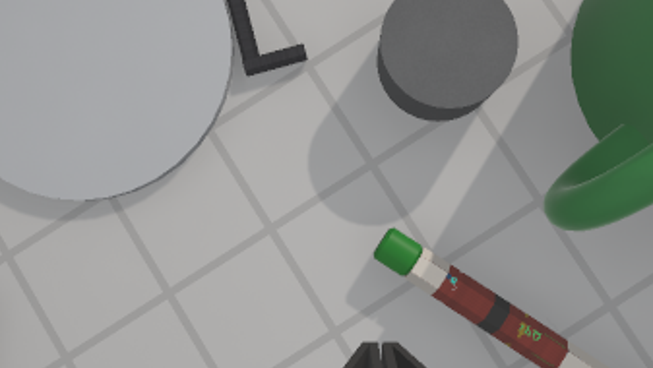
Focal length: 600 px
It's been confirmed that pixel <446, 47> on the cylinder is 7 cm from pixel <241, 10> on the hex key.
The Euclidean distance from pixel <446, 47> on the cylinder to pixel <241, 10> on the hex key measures 7 cm.
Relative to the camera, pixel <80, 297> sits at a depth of 20 cm.
